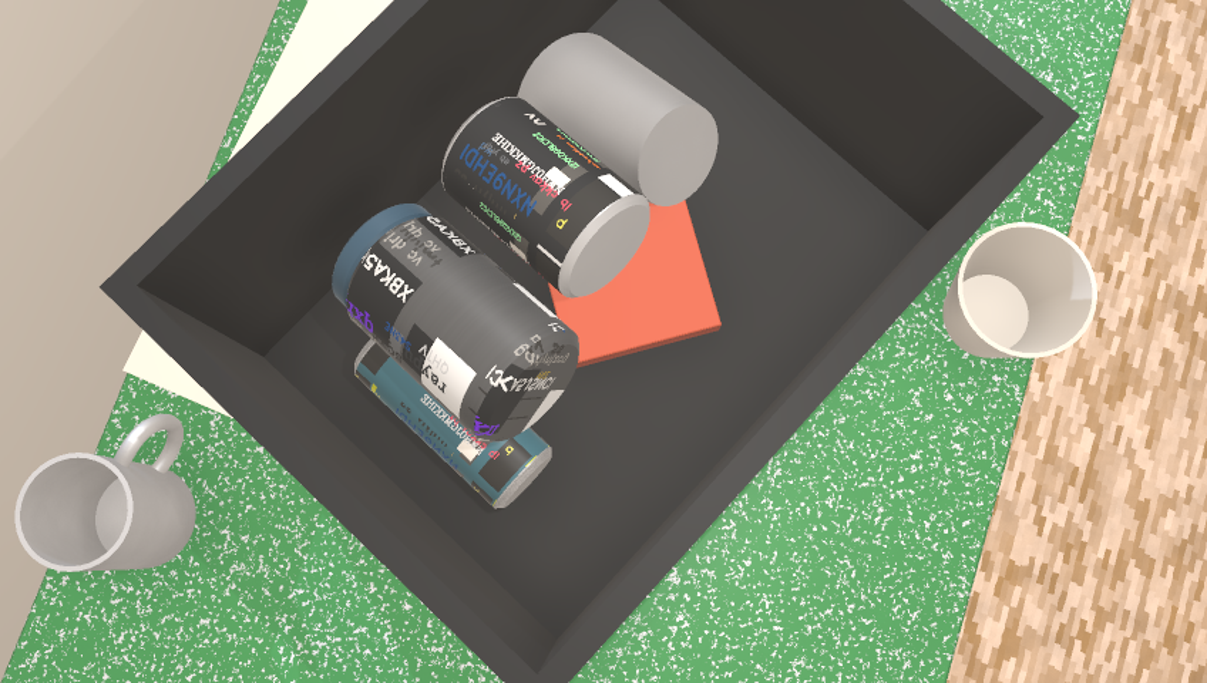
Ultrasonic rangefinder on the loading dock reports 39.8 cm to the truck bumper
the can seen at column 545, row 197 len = 12.5 cm
